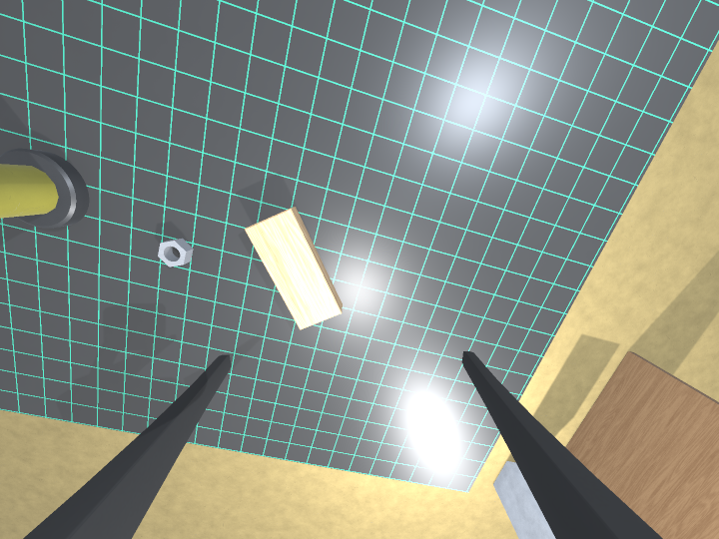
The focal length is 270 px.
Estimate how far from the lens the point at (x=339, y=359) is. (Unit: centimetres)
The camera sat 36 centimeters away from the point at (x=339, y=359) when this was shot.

36 centimeters

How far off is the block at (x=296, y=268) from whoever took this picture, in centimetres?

29.2 centimeters

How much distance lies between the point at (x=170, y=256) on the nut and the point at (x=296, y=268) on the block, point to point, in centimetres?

14.6 centimeters

